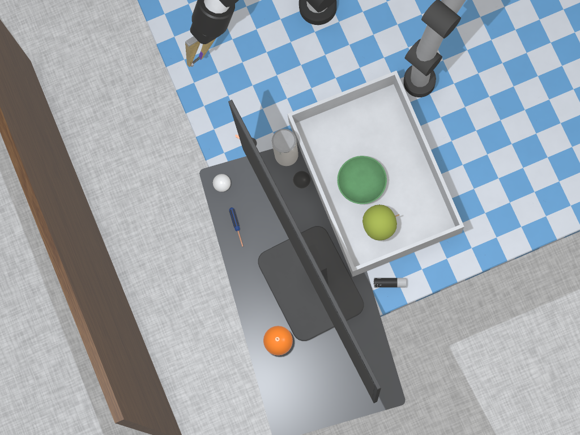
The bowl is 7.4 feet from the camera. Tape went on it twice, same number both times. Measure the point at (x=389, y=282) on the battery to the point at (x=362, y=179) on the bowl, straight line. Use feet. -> Around 0.6 feet
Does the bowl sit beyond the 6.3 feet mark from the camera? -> Yes
